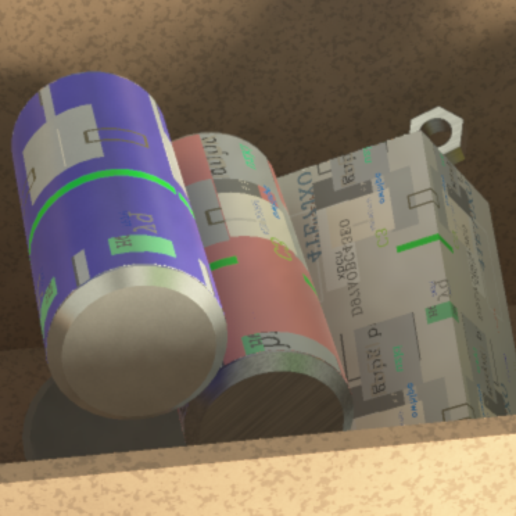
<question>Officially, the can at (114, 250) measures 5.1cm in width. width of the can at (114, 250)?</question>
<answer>5.1cm</answer>
